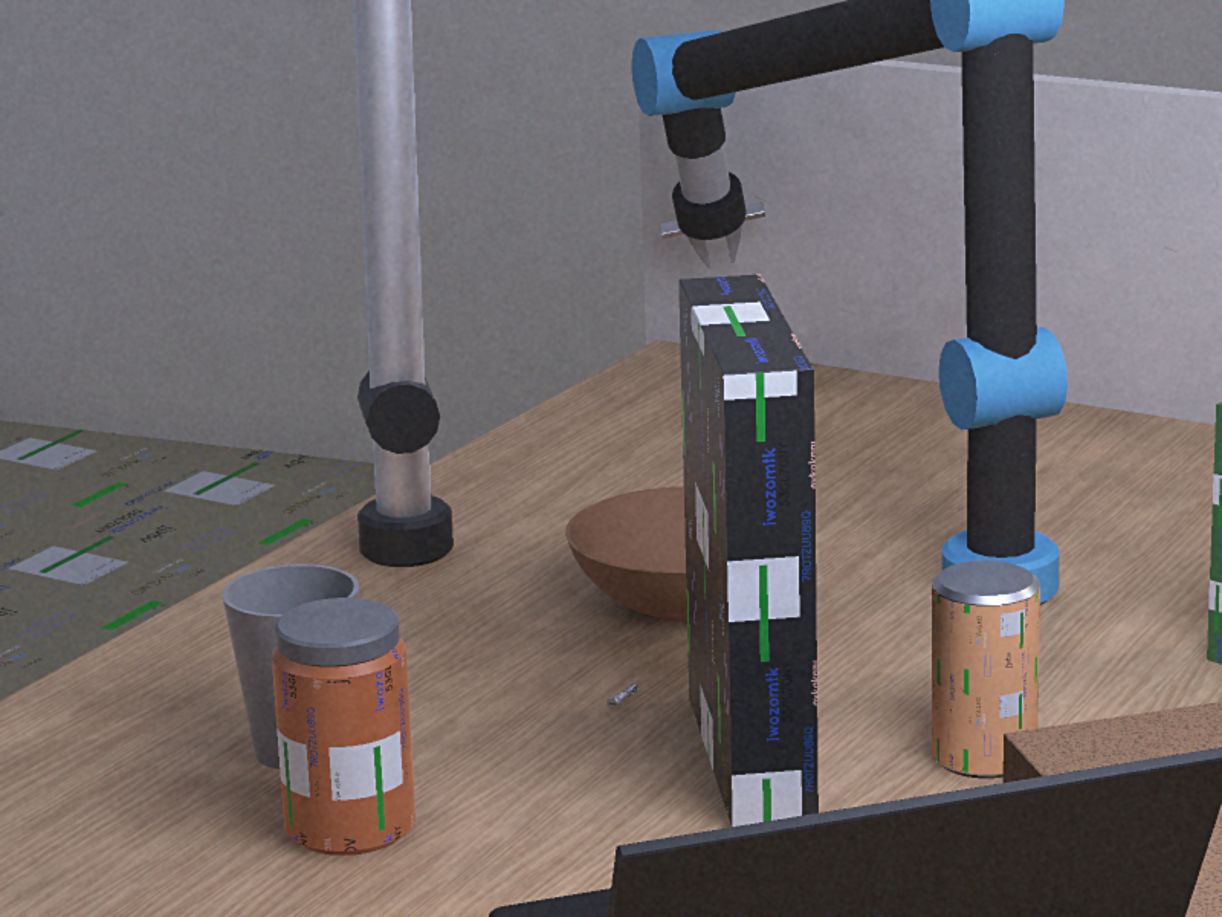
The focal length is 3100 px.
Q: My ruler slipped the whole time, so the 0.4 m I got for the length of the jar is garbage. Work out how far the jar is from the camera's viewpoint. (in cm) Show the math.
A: True size ≈ 15.1 cm
Edge pixels: (334, 598), (353, 852)
Size in the image = √((353 − 334)² + (852 − 598)²) = 255 px
Depth = focal length × true size / size in the image = 3100 × 15.1 / 255 = 183.6 cm
